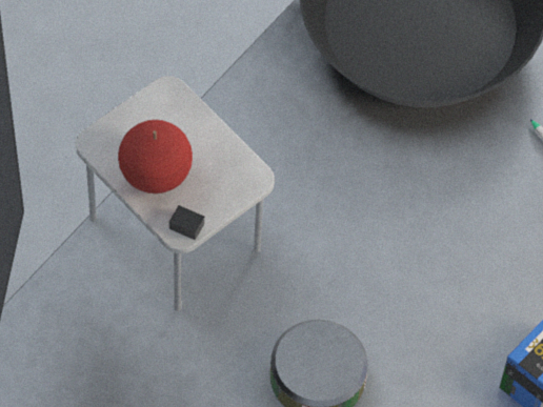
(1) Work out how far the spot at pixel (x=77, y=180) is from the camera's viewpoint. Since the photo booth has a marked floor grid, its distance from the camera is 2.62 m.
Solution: 2.62 m
